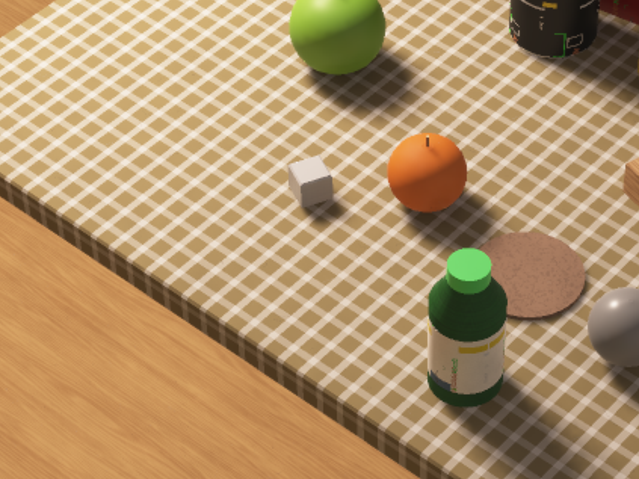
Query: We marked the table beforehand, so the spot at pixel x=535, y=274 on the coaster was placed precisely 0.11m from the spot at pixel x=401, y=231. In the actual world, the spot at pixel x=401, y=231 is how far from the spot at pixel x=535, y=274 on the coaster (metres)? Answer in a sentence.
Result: In the real scene, the spot at pixel x=535, y=274 on the coaster and the spot at pixel x=401, y=231 are separated by 0.11m, point to point.
